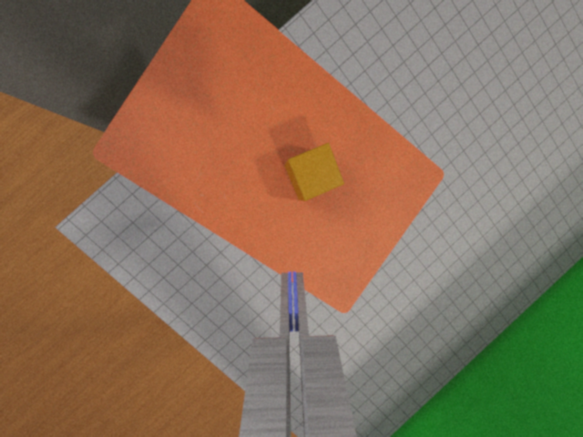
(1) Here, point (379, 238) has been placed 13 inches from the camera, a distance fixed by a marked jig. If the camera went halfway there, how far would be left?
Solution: 6.5 inches
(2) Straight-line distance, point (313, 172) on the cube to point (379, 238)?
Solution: 6.5 inches
